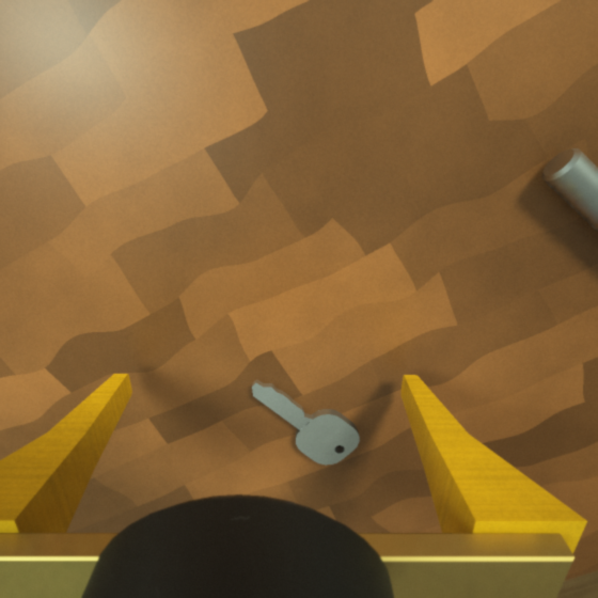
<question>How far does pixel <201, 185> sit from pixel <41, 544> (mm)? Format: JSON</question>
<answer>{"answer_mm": 99}</answer>
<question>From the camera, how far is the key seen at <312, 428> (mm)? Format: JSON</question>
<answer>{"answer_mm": 163}</answer>
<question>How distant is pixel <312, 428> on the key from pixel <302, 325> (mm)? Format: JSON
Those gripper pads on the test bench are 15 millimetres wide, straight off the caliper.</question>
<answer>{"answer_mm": 43}</answer>
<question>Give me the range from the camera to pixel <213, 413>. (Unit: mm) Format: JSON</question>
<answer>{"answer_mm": 164}</answer>
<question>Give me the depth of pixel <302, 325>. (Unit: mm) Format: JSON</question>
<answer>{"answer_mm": 149}</answer>
